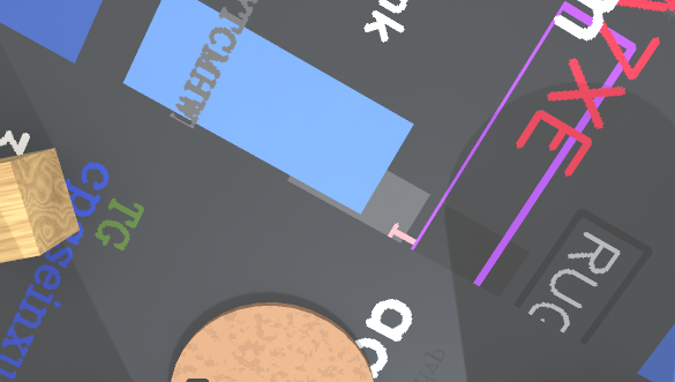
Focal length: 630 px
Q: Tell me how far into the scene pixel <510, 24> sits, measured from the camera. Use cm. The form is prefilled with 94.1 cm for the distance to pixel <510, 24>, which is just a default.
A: about 25.4 cm
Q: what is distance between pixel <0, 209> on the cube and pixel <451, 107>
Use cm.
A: about 18.1 cm
